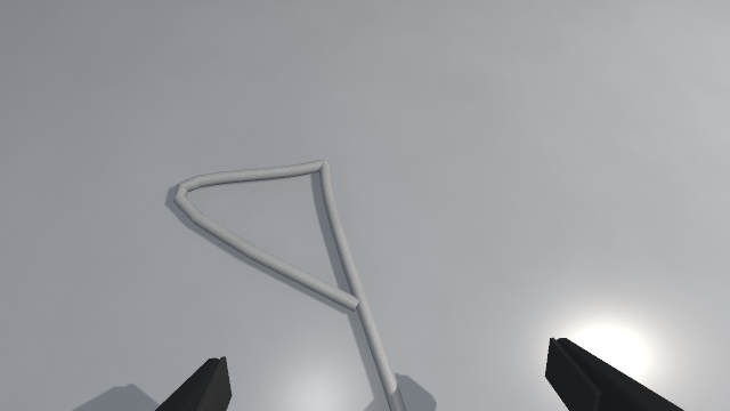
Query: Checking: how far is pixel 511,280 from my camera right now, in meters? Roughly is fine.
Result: It's roughly 0.16 m from the lens.
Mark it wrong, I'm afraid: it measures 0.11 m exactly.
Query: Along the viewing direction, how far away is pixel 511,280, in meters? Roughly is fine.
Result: 0.11 m.
